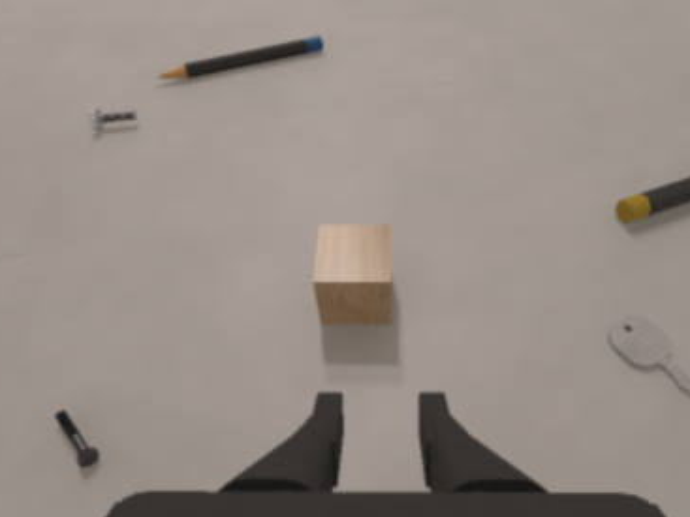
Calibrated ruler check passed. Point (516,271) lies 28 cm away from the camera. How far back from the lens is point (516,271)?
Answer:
That's 28 cm.
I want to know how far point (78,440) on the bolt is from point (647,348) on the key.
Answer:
I get 26.4 cm.
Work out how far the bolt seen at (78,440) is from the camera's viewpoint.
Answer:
Depth: 22.8 cm.
